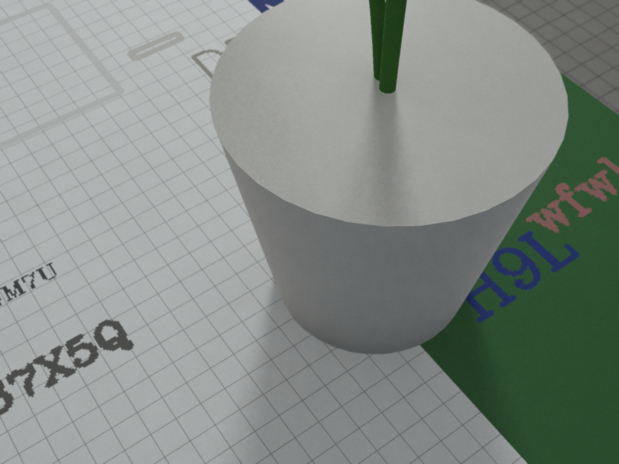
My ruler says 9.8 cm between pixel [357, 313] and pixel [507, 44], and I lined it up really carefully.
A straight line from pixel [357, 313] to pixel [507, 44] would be 9.8 cm long.
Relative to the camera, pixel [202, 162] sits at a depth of 34.9 cm.
